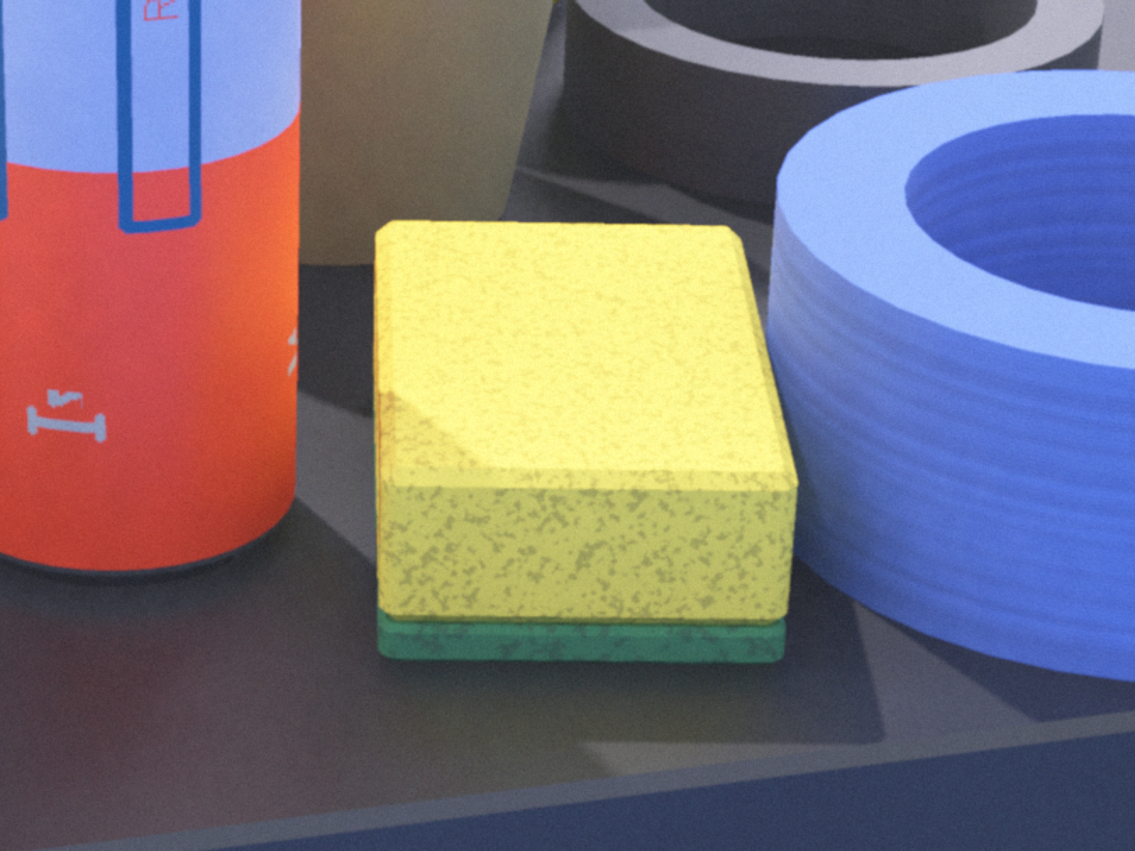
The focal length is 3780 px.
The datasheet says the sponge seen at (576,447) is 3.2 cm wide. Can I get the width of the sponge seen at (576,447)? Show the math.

Real size: about 3.2 cm, as given
Answer: 3.2 cm
